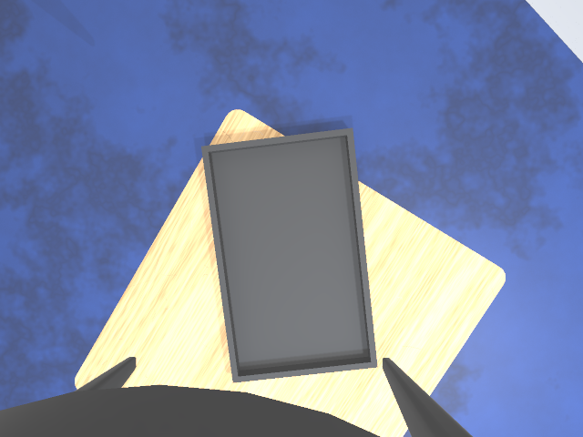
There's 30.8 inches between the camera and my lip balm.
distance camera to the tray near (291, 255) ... 13.5 inches
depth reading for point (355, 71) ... 13.1 inches
